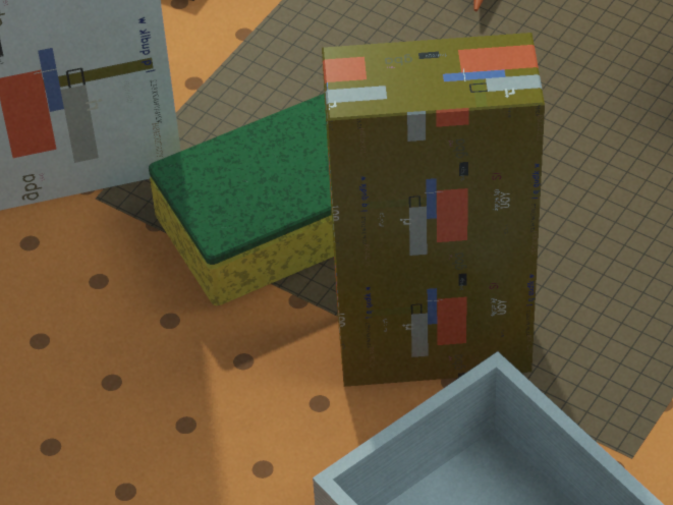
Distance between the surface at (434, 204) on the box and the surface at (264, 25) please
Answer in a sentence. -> I get 27.5 cm.
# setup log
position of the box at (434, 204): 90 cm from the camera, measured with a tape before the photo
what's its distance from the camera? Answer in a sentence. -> It's 90 cm.
